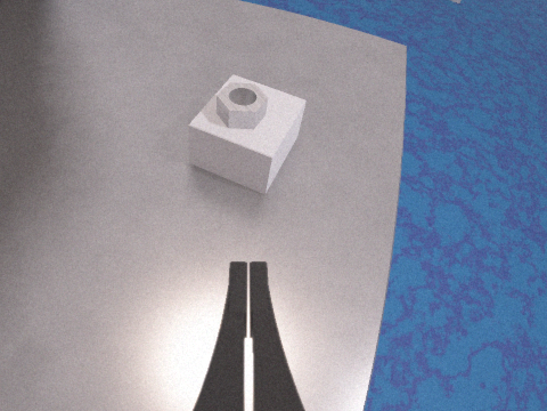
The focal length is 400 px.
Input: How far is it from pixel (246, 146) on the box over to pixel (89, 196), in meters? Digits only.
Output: 0.15
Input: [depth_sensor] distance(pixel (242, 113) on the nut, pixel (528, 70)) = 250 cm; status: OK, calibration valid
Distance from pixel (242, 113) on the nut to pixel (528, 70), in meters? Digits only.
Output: 2.5
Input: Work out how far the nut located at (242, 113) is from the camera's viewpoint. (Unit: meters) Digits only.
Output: 0.305
